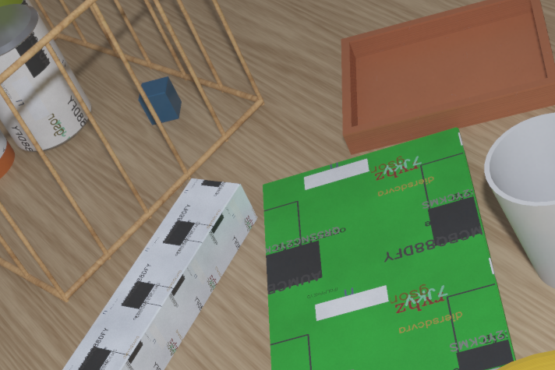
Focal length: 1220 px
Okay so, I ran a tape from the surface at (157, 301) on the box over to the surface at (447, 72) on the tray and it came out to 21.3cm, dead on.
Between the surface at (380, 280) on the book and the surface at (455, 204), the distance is 5.6cm.
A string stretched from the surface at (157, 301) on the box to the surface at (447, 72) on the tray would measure 21.3cm.
